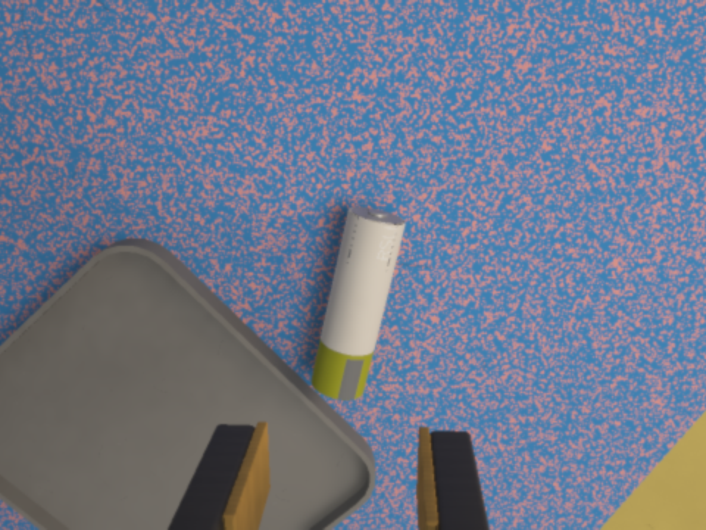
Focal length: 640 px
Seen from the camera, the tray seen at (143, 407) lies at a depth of 261 millimeters.
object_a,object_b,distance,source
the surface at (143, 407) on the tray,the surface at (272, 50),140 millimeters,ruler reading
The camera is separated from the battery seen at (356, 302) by 214 millimeters.
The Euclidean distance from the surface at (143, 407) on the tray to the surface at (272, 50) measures 140 millimeters.
